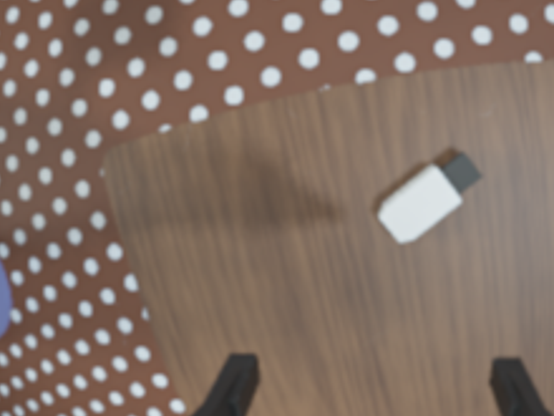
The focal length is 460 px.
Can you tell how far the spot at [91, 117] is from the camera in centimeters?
26.7 cm
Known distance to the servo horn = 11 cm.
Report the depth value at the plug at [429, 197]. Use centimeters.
22.5 cm
